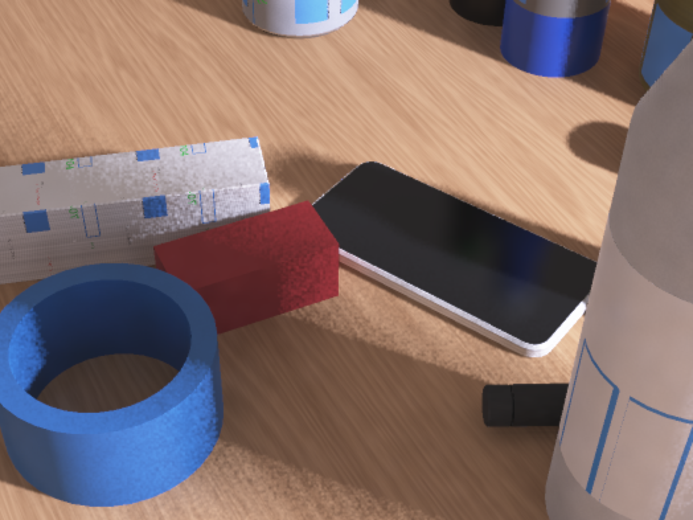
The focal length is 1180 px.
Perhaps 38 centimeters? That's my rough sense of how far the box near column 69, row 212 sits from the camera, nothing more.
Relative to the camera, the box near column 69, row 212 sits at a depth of 56 centimeters.
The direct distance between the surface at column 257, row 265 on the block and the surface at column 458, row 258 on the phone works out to 10.5 centimeters.
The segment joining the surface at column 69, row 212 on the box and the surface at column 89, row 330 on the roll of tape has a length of 6.2 centimeters.
